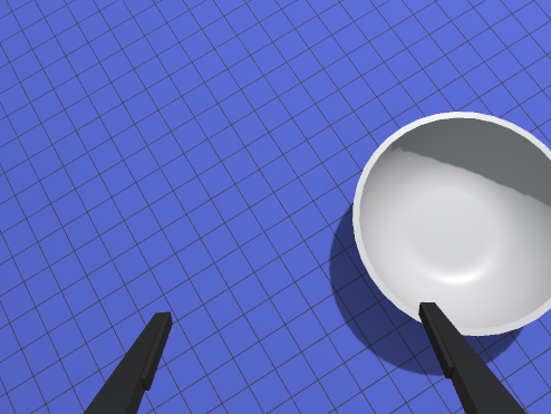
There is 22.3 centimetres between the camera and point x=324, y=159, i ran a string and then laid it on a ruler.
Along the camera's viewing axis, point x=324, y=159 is 22.3 centimetres out.
